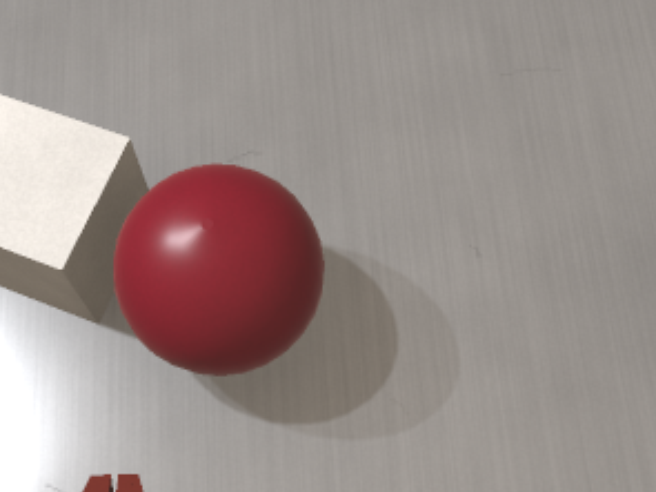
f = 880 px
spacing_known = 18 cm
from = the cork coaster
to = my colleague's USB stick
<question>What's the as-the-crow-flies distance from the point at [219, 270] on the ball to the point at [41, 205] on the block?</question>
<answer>Around 4.3 cm, point to point.</answer>
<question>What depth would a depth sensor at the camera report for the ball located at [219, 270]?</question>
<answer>15.7 cm or so.</answer>
